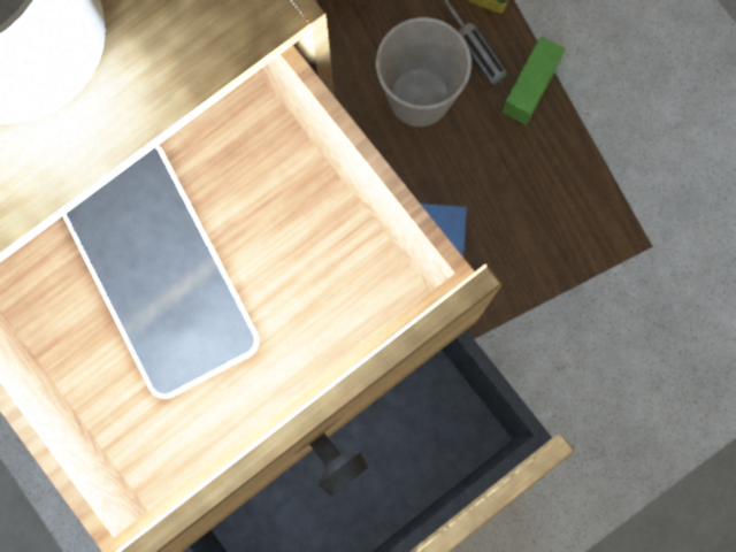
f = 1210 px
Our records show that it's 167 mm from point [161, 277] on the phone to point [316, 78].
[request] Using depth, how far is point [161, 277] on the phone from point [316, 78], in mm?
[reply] 167 mm
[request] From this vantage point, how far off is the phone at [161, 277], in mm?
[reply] 697 mm
